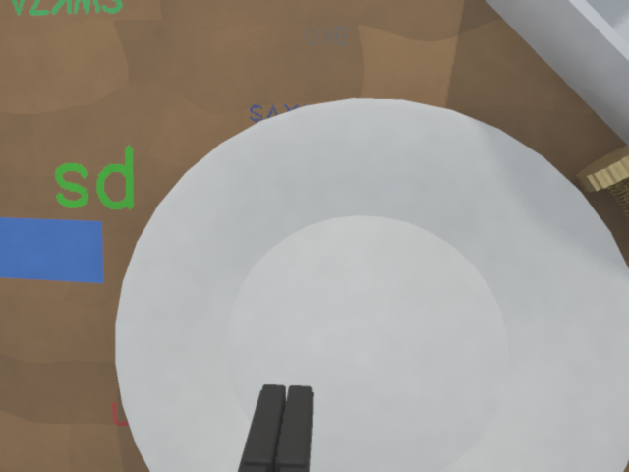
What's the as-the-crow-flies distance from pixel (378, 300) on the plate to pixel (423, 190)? around 5.3 cm
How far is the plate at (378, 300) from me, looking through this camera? around 20.8 cm
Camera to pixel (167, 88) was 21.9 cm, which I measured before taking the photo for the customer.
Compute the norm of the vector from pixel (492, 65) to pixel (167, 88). around 14.8 cm
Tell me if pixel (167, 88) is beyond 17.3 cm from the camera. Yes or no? yes
